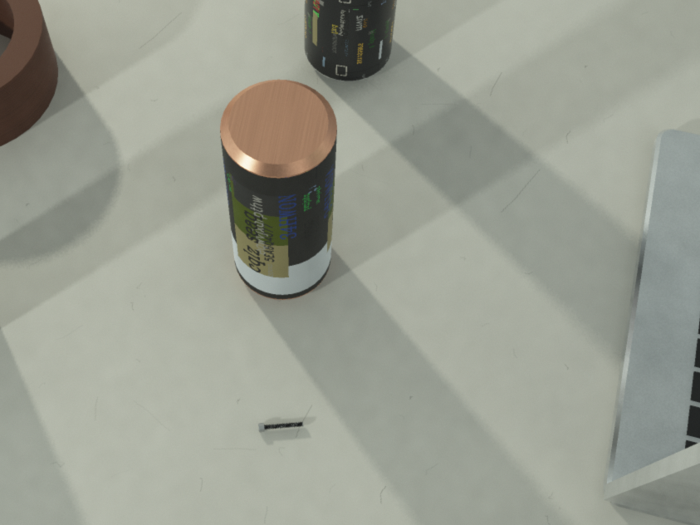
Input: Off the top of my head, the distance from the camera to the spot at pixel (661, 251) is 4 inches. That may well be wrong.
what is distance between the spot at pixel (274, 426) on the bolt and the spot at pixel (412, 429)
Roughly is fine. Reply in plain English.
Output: Approximately 3 inches.
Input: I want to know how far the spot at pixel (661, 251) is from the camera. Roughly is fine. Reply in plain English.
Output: 25 inches.
